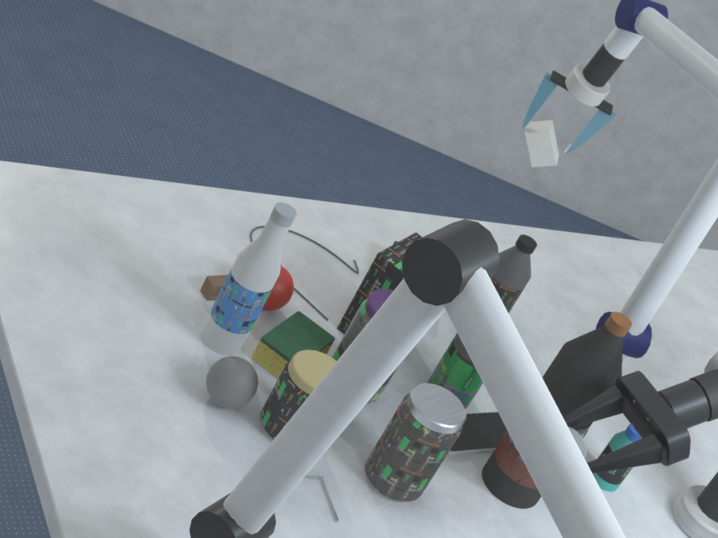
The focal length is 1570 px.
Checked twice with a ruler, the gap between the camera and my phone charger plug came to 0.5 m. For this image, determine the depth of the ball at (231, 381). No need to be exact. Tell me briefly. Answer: The camera is 2 m from the ball at (231, 381).
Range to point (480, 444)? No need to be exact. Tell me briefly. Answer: I'd estimate 2.2 m.
